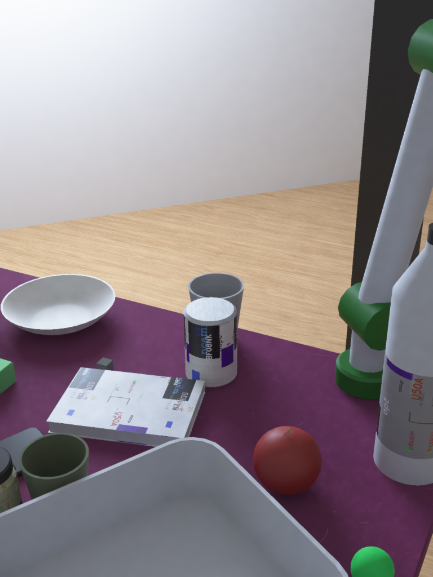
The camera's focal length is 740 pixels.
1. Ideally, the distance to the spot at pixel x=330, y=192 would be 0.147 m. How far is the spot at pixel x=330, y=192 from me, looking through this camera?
4.192 m
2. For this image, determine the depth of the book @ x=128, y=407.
0.977 m
